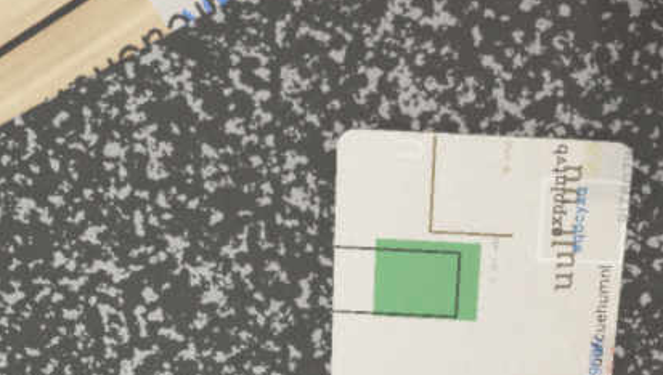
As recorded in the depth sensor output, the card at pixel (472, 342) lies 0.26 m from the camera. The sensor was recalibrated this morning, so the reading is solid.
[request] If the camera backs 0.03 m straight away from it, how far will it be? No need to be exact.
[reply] 0.29 m.
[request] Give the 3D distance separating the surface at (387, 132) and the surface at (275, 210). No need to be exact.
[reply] 0.03 m.
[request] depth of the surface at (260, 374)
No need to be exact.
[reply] 0.27 m.
